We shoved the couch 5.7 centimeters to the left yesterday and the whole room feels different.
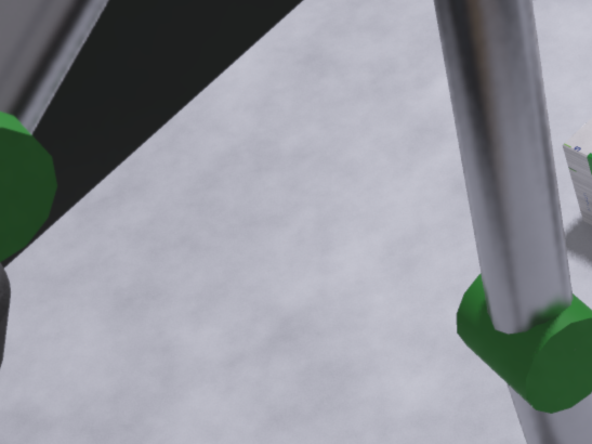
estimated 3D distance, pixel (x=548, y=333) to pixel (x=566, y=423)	7.8 centimeters
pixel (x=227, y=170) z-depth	147.7 centimeters
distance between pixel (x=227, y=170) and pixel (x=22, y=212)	73.3 centimeters
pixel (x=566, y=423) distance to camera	110.5 centimeters
